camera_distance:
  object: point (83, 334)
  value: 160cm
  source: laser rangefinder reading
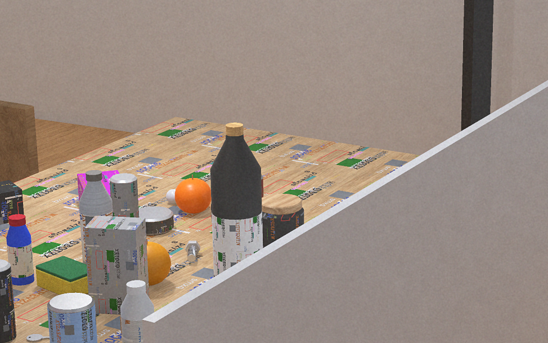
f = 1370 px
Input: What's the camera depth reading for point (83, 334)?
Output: You said it's 160cm.
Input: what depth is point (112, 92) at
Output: 471cm from the camera.
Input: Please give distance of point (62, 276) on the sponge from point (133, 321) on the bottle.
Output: Straight line: 24cm.
